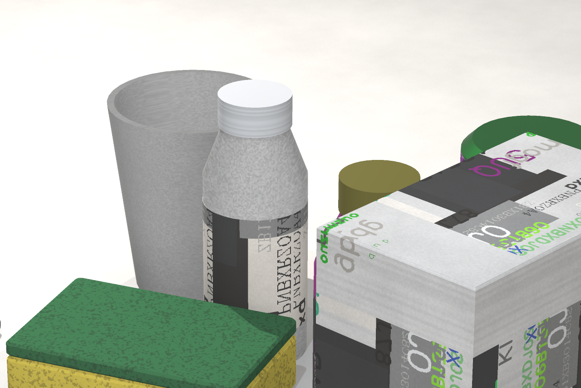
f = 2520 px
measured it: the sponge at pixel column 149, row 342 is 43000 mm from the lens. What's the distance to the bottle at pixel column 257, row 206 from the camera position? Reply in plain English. Roughly 1002 mm from the viewpoint.
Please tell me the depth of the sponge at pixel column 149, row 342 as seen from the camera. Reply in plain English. Roughly 988 mm. The 43000 mm figure must have the wrong number or unit.
